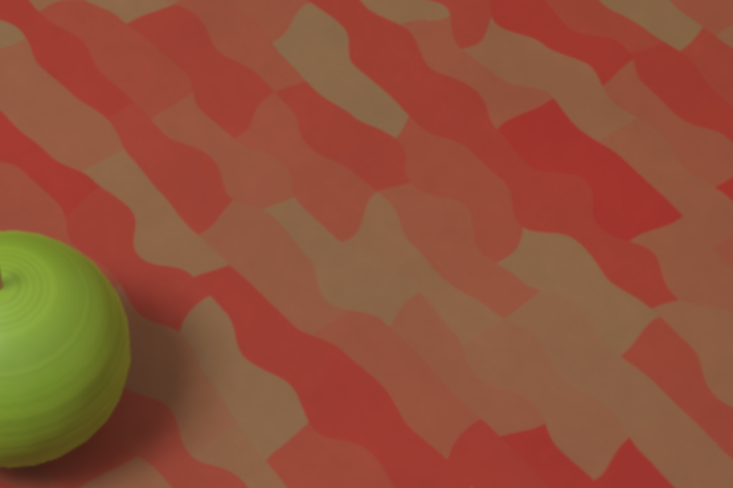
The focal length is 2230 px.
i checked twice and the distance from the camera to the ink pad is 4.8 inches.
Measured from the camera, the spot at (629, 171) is 26.3 inches away.
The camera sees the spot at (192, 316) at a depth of 25 inches.
